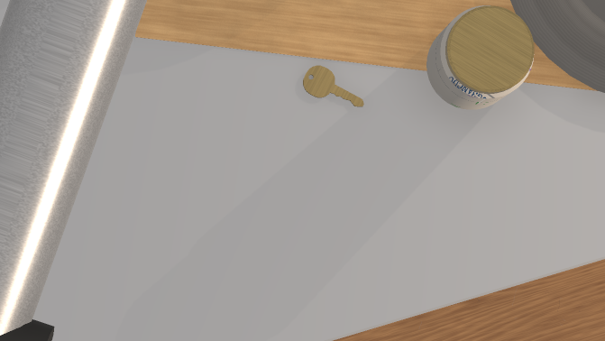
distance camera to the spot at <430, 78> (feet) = 5.7
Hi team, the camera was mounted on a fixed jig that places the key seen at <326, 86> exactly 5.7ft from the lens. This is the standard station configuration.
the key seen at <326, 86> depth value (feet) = 5.7
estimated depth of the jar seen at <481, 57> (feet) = 5.4
